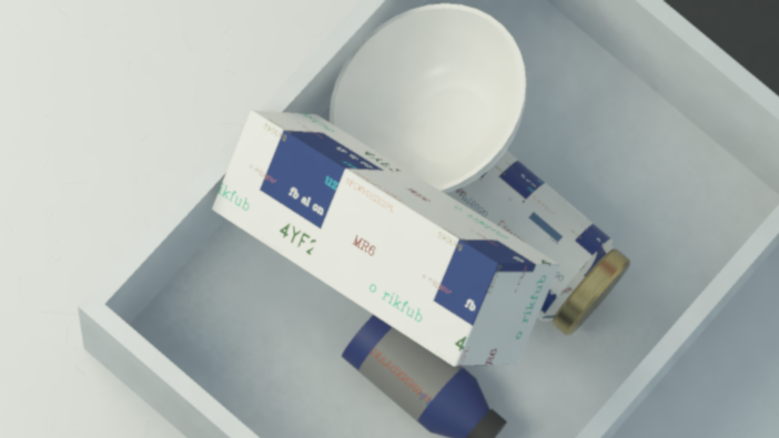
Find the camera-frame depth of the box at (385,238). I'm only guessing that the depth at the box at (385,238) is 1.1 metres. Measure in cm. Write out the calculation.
True span ≈ 22.3 cm
Edges: (236, 148), (530, 329)
Span in pixels = √((530 − 236)² + (329 − 148)²) = 345 px
Focal length ≈ 3320 px
Depth = focal length × true span ÷ span in pixels = 3320 × 22.3 ÷ 345 = 214.6 cm
